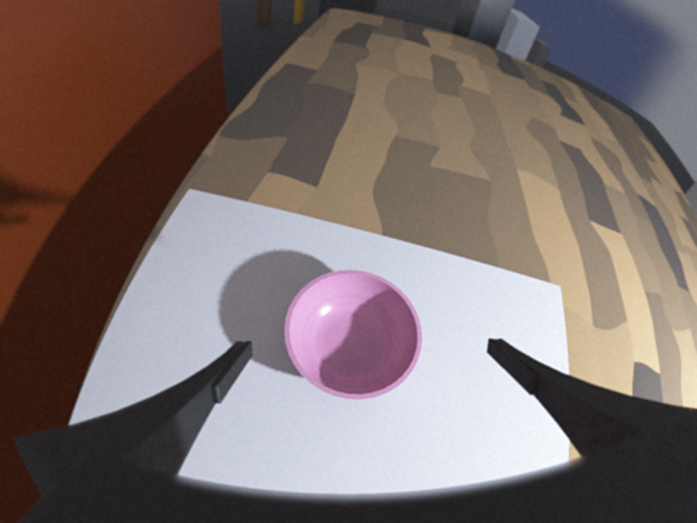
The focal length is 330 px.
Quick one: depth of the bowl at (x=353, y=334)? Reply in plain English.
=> 22.3 cm.
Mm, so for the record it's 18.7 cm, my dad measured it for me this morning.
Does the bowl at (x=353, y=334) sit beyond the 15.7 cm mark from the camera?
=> yes
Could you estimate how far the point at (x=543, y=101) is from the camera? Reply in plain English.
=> It's 45 cm away.
